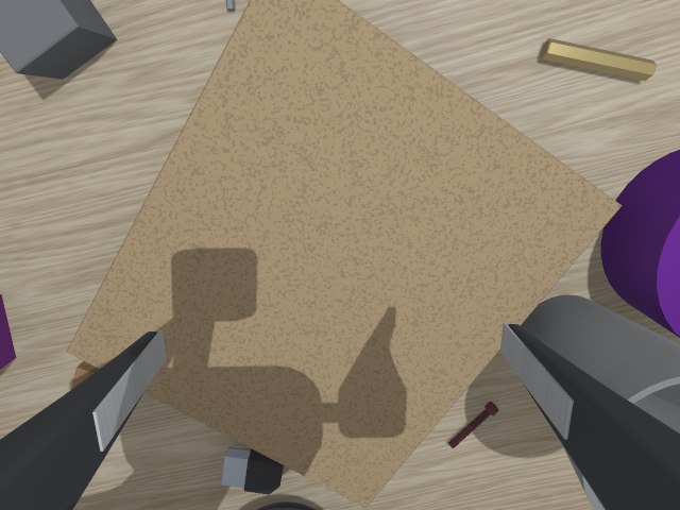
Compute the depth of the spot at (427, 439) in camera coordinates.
Around 30 cm.

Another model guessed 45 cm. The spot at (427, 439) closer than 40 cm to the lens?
Yes

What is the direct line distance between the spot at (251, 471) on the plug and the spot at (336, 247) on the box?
The distance is about 16 cm.

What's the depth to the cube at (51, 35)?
19 cm or so.

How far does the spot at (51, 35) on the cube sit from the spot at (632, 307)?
~33 cm

